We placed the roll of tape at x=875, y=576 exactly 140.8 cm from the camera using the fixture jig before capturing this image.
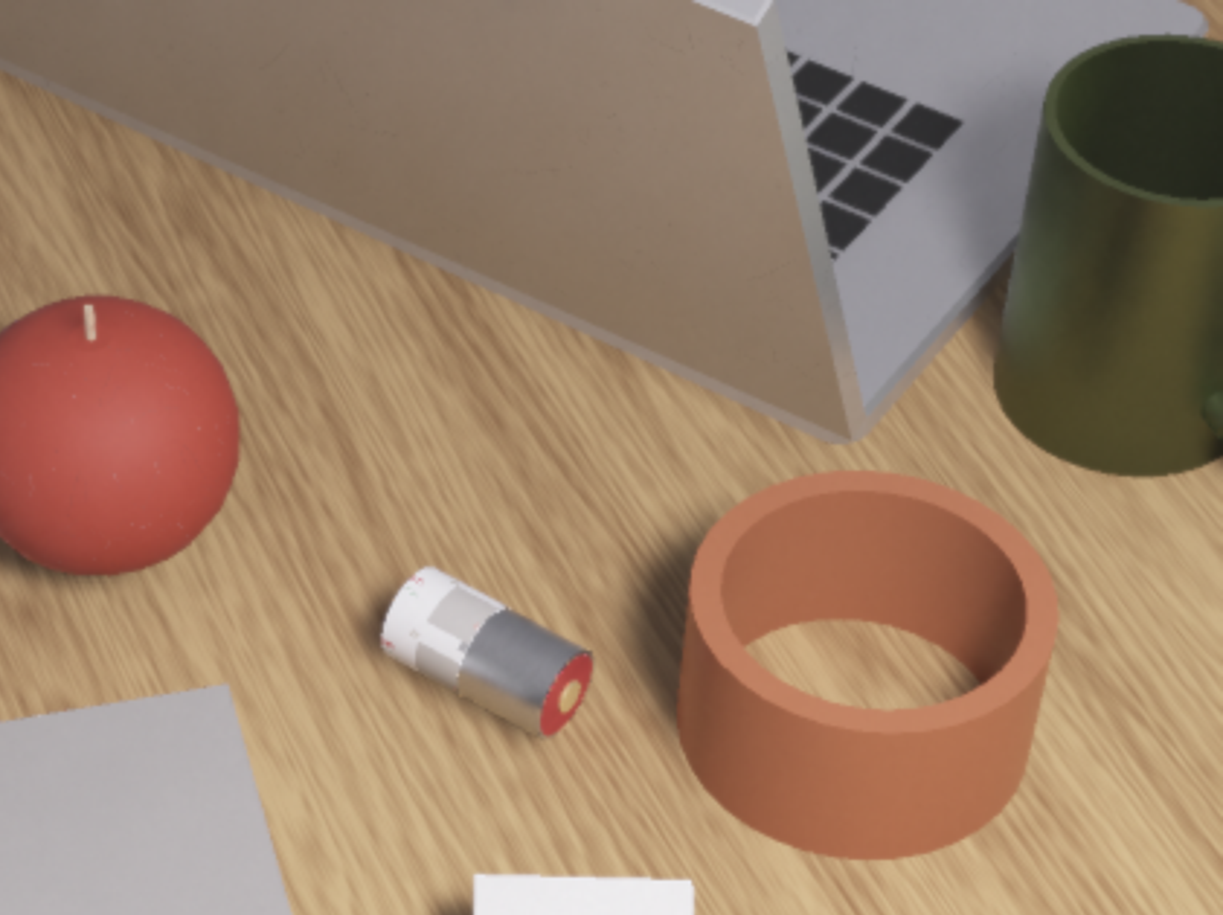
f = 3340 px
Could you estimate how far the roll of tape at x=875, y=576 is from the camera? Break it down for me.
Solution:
Distance = 140.8 cm (from the question)
Answer: 140.8 cm
